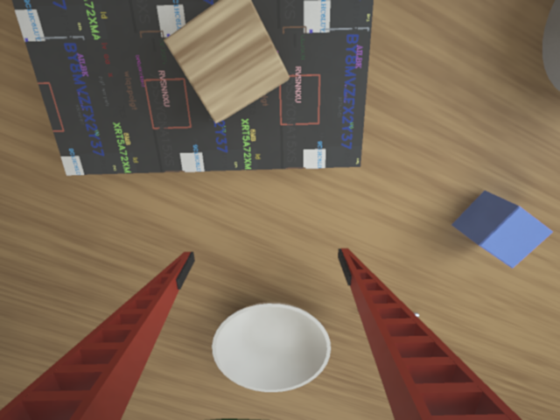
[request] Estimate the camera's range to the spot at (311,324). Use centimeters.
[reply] 24.6 centimetres
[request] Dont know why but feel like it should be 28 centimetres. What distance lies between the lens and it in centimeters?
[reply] 24.6 centimetres
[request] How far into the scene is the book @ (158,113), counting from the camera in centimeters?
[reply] 17.5 centimetres
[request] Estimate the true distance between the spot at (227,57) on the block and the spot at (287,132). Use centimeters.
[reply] 5.7 centimetres
